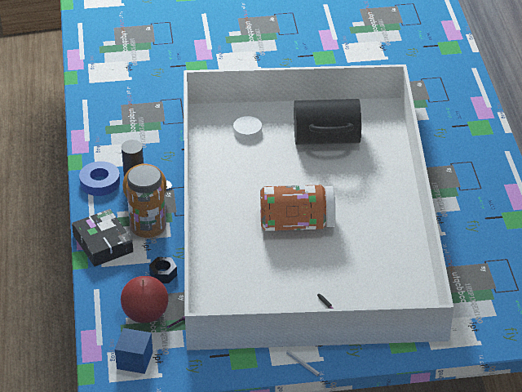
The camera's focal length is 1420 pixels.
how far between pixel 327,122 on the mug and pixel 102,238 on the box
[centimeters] 45 centimetres
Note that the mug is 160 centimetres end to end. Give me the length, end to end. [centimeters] It looks closer to 12 centimetres, so I'd double-check that 160 centimetres.
